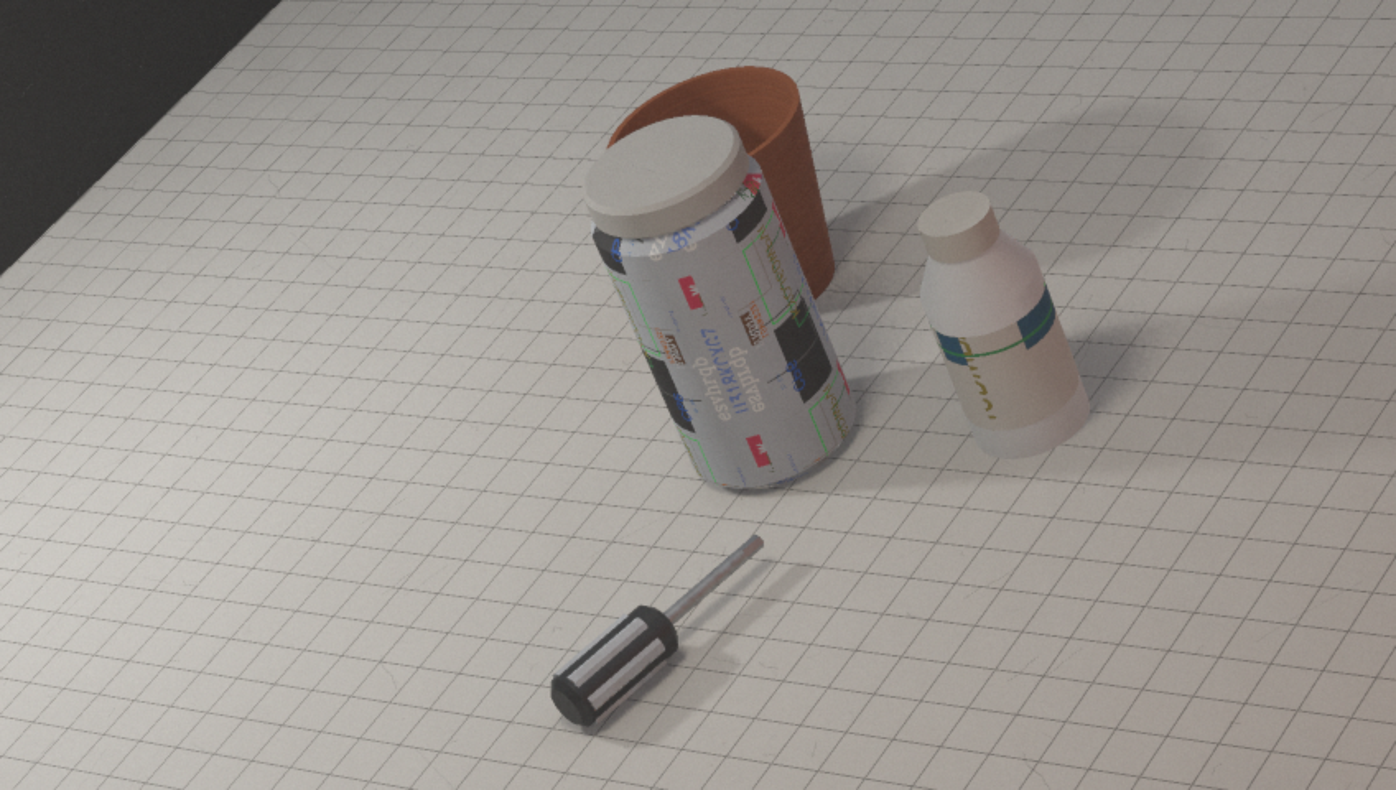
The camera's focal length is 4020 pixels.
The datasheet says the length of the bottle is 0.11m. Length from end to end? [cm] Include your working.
True span = 11.0 cm, as given
No estimate is needed, so the answer is 11.0 cm.
